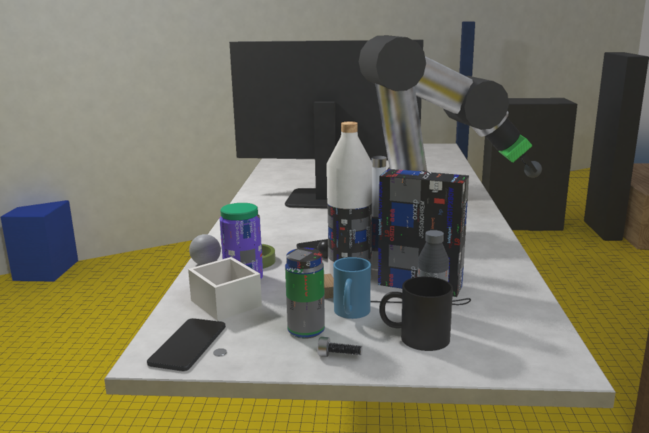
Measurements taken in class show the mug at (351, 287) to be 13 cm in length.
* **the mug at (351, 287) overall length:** 13 cm
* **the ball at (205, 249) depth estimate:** 152.3 cm
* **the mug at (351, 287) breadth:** 7.5 cm
